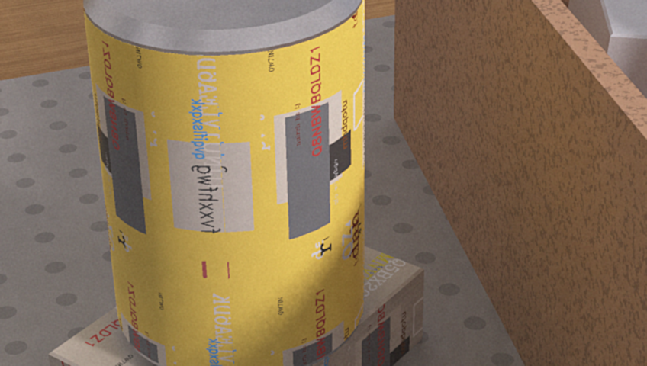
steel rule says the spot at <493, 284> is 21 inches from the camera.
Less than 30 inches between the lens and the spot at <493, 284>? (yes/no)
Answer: Yes.
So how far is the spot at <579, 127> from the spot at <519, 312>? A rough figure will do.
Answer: 4 inches.
